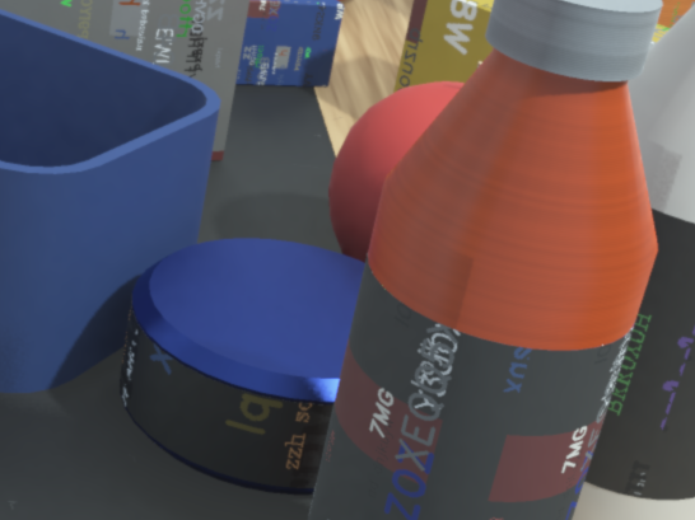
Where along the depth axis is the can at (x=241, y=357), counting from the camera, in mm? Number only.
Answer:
375
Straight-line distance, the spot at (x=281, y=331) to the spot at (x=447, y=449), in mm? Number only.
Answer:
105
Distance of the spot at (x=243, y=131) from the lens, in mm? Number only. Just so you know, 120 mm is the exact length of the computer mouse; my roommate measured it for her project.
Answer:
610
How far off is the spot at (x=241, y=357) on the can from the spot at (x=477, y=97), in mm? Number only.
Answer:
116
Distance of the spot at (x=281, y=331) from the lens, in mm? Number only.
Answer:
392
